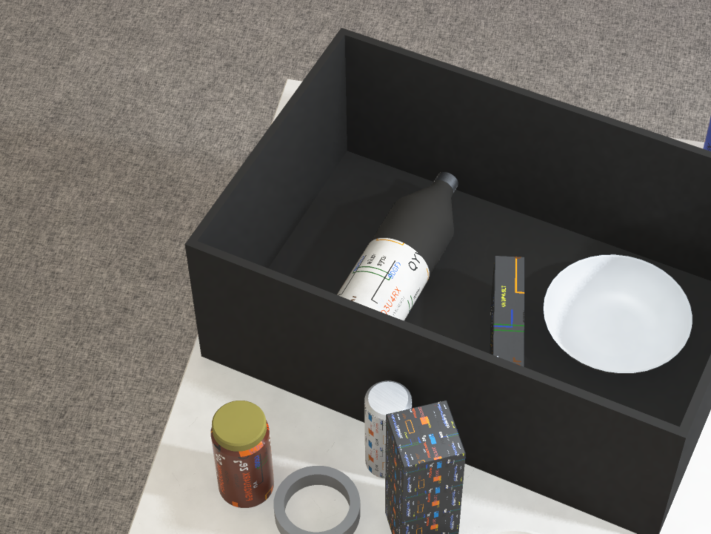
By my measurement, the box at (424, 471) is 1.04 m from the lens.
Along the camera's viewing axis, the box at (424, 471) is 1.04 m out.
